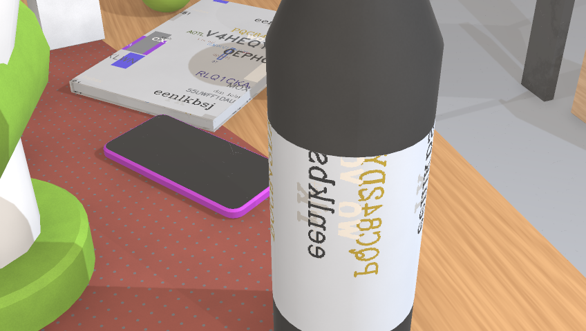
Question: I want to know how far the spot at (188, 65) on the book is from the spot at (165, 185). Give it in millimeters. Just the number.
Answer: 175

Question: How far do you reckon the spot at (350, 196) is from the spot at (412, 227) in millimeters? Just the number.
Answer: 43

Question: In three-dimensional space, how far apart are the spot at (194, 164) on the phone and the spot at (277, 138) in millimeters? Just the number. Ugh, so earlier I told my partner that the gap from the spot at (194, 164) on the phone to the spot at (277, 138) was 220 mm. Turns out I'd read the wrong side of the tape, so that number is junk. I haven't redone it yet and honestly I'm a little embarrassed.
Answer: 241

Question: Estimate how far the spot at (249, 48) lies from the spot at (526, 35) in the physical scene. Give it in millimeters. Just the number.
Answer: 2457

